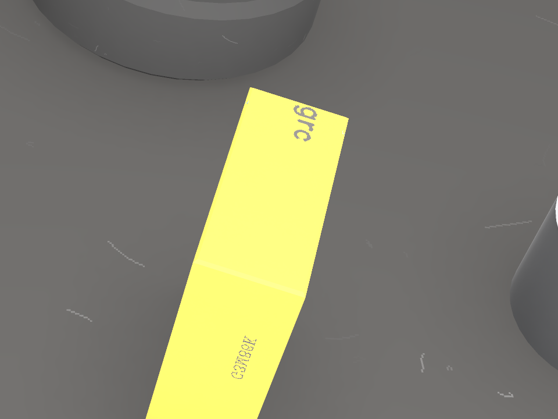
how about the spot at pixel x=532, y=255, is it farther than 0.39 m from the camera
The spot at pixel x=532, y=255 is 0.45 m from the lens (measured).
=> Yes.
